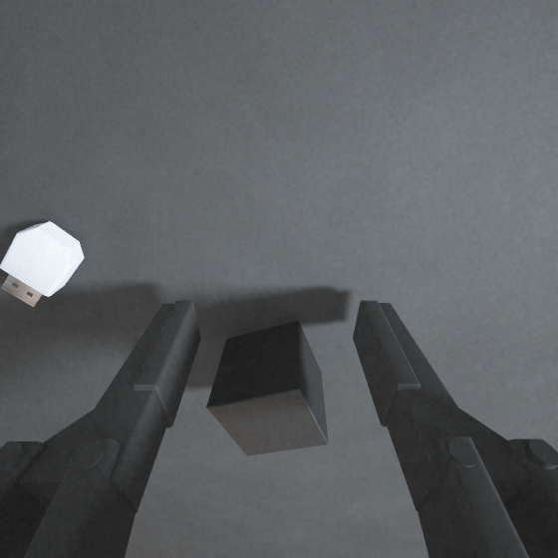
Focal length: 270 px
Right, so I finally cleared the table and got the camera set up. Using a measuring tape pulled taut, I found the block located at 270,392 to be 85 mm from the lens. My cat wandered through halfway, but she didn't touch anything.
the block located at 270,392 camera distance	85 mm
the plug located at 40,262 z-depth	90 mm
